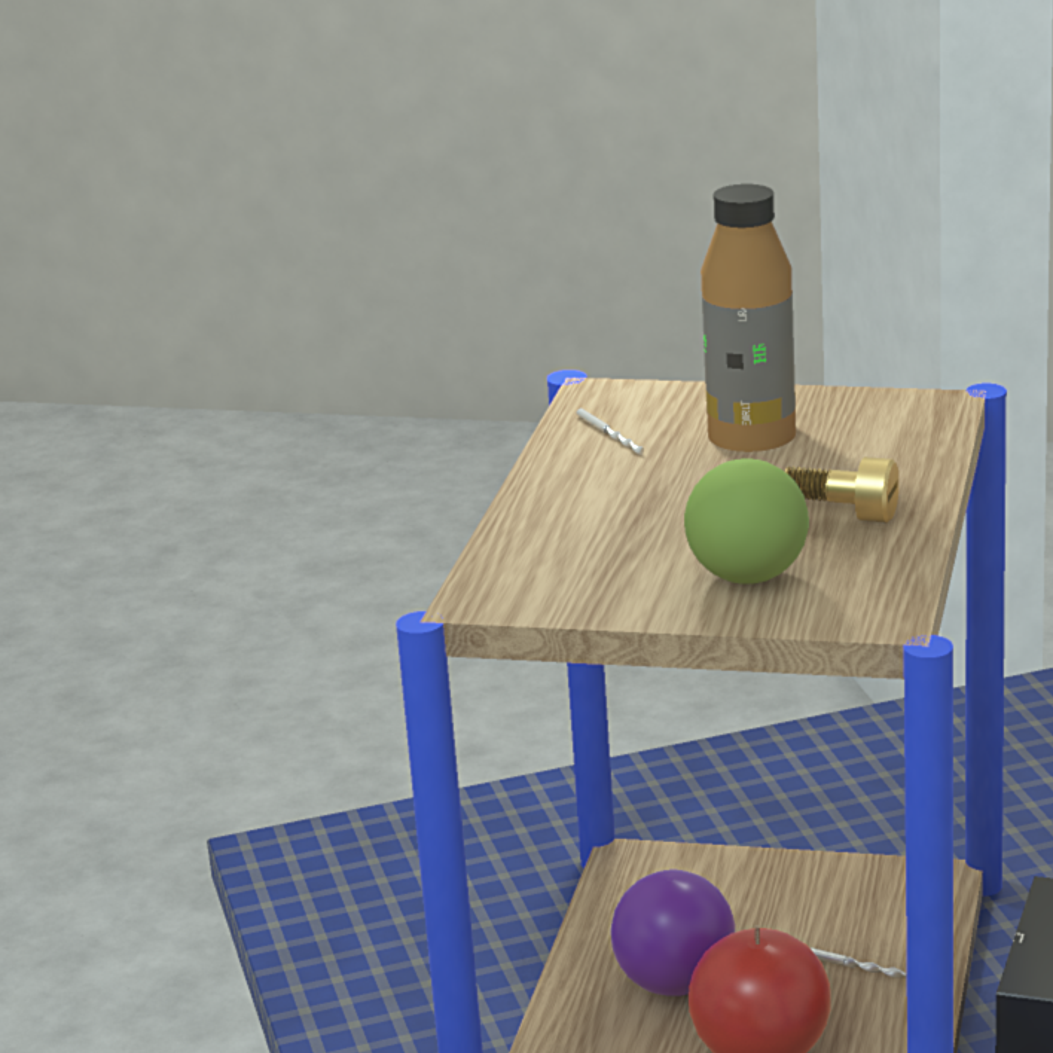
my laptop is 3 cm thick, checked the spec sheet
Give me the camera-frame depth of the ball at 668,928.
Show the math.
True size ≈ 5.3 cm
Edge pixels: (623, 894), (702, 955)
Size in pixels = √((702 − 623)² + (955 − 894)²) = 100 px
Focal length ≈ 2700 px
Depth = focal length × true size ÷ size in pixels = 2700 × 5.3 ÷ 100 = 143.1 cm
